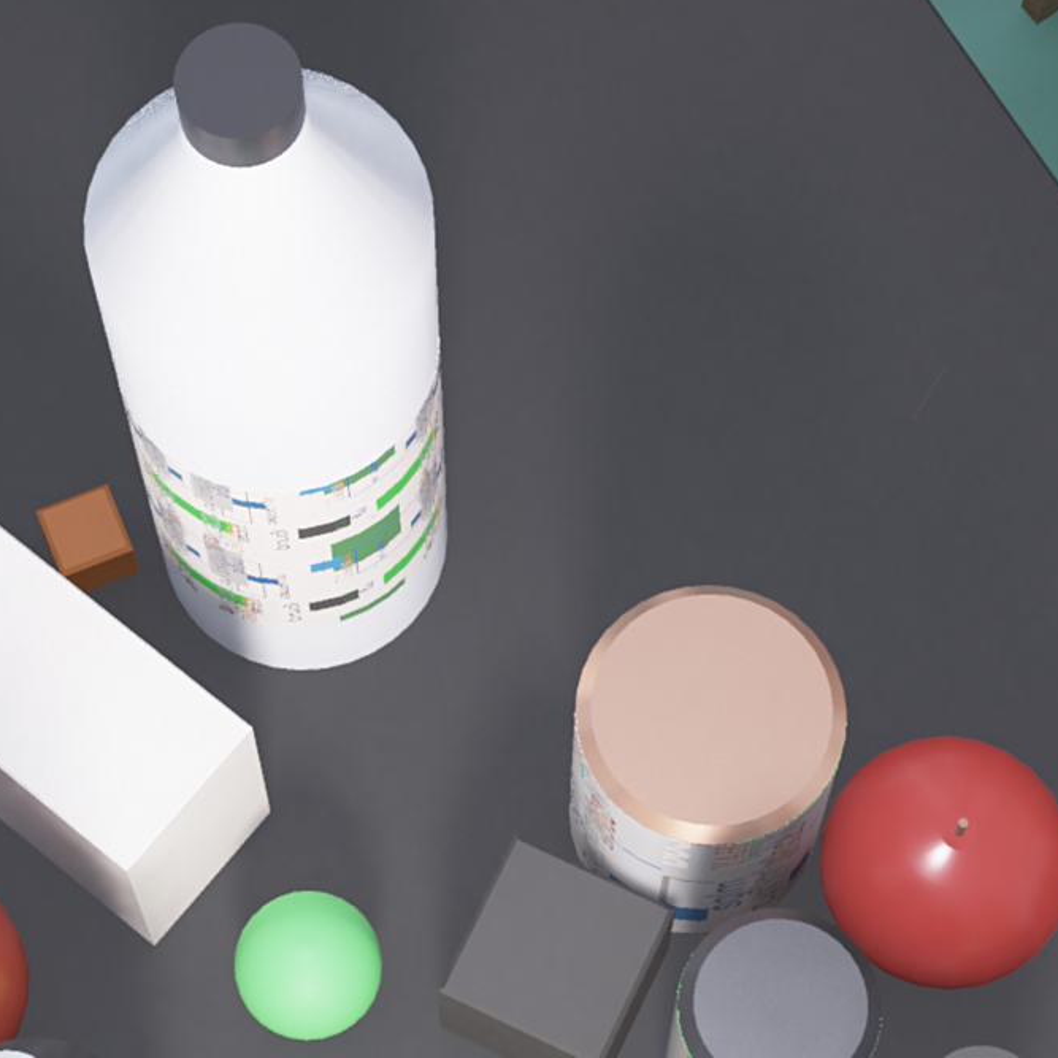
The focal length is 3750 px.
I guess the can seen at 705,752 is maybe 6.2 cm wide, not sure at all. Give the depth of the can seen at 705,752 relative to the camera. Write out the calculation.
Actual size ≈ 7.1 cm
Edge pixels: (575, 727), (828, 791)
Size in pixels = √((828 − 575)² + (791 − 727)²) = 261 px
Distance = focal length × actual size ÷ size in pixels = 3750 × 7.1 ÷ 261 = 102.0 cm
